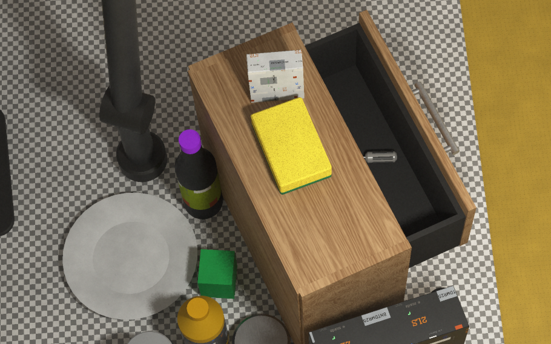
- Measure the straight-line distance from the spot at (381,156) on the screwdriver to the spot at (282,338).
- About 0.3 m, straight-line.
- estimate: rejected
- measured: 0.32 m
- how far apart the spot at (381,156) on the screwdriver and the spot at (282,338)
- From what you told me, 0.32 m.
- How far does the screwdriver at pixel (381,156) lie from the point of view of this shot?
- The camera is 2.16 m from the screwdriver at pixel (381,156).
